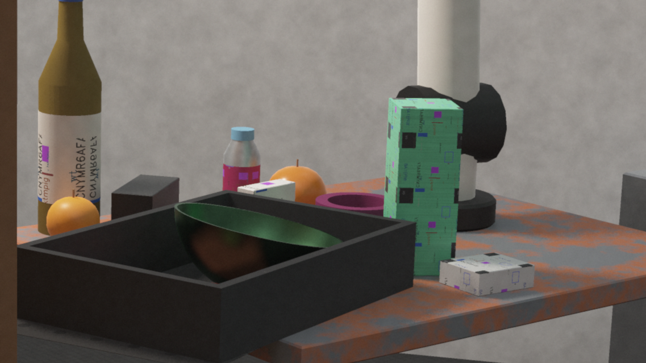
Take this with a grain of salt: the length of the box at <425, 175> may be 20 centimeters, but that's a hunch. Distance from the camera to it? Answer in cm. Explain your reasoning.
Actual size ≈ 20.5 cm
Opposite edges: (418, 275), (426, 98)
Size in the image = √((426 - 418)² + (275 - 98)²) = 177 px
Focal length ≈ 1880 px
Depth = focal length × actual size / size in the image = 1880 × 20.5 / 177 = 217.7 cm
